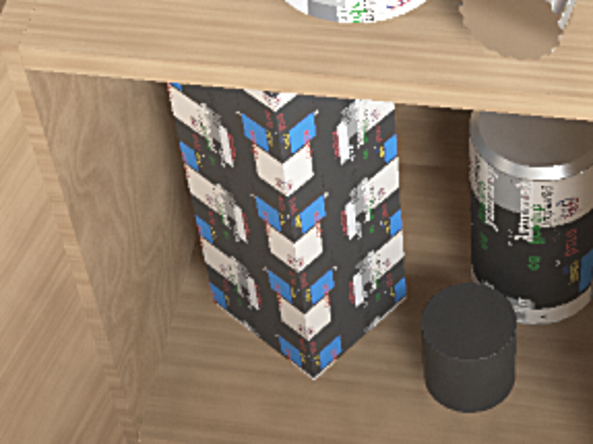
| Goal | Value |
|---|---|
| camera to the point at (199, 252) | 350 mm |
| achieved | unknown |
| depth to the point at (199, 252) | 924 mm |
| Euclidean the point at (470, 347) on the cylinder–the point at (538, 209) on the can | 74 mm |
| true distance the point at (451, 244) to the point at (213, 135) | 192 mm |
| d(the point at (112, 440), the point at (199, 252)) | 128 mm |
